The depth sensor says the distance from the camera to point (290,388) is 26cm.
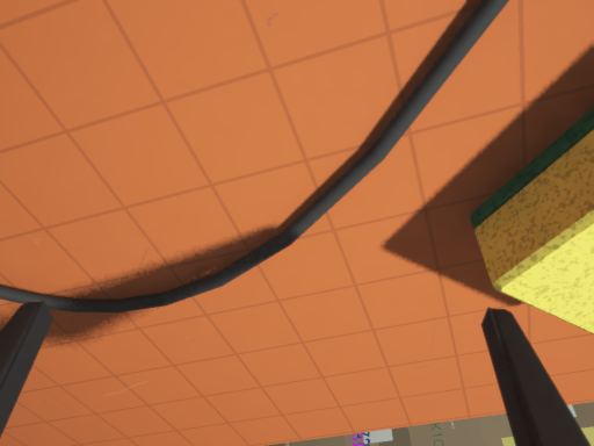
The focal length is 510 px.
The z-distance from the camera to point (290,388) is 26cm.
